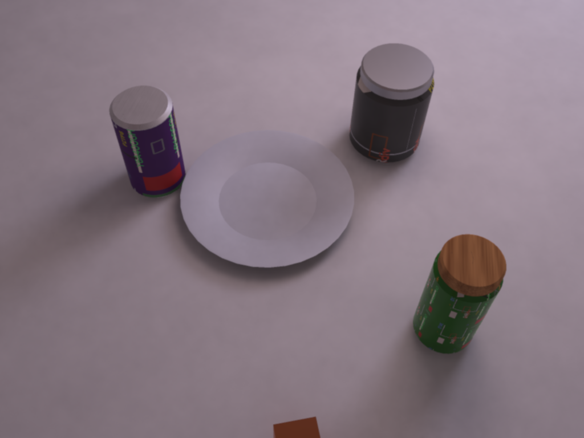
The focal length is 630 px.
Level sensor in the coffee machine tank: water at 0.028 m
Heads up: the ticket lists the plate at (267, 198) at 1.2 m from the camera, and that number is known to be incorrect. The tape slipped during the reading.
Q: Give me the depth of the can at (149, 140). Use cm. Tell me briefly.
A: Roughly 66.1 cm from the viewpoint.
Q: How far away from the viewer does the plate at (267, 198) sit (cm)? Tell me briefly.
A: Estimated at 74.1 cm.
